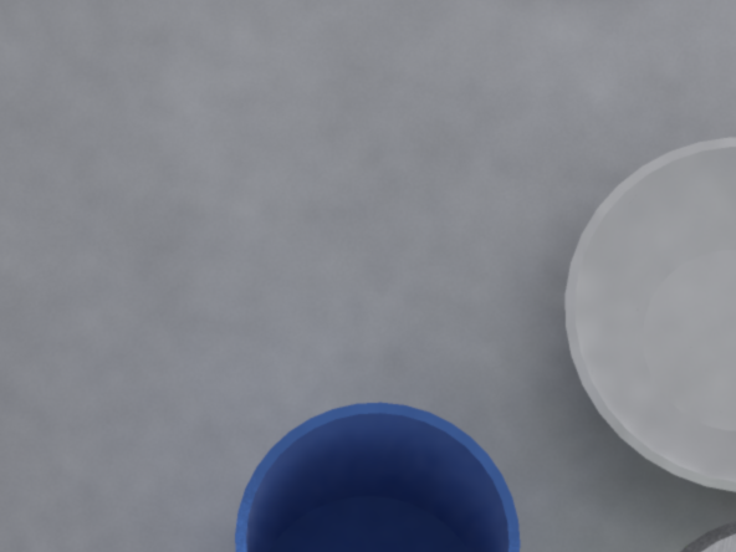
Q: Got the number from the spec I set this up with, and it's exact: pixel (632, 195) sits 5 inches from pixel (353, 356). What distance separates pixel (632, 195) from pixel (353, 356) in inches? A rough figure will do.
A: 5 inches.
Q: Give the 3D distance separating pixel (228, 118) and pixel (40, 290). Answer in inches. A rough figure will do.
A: 4 inches.
